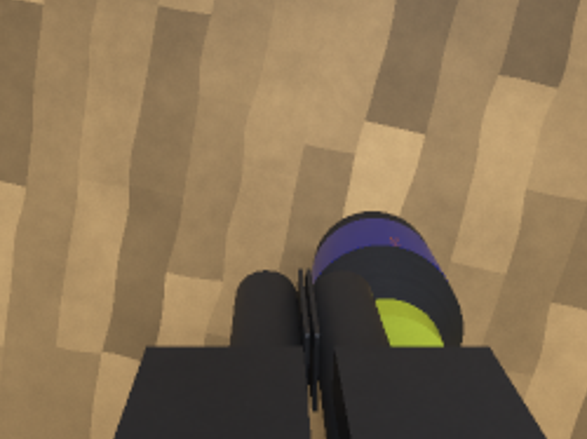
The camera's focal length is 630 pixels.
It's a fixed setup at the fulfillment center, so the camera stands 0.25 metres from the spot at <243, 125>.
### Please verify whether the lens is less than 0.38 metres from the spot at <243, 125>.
Yep.

